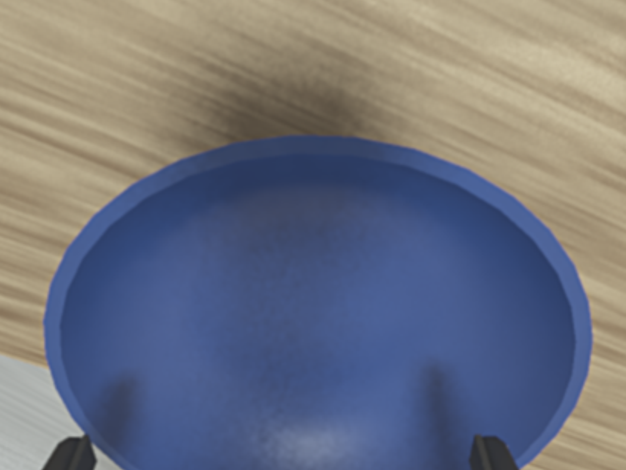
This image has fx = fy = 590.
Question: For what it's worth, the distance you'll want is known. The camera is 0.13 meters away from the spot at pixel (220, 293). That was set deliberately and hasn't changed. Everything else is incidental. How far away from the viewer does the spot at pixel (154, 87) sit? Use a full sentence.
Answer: The spot at pixel (154, 87) is at a depth of 0.109 meters.

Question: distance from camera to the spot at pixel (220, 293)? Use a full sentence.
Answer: The distance from the camera to the spot at pixel (220, 293) is 0.13 meters.

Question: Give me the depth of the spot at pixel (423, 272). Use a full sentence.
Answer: The spot at pixel (423, 272) has a depth from the camera of 0.125 meters.

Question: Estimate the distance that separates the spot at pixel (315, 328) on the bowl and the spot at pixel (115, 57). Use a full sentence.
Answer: In the real scene, the spot at pixel (315, 328) on the bowl and the spot at pixel (115, 57) are separated by 0.071 meters, point to point.

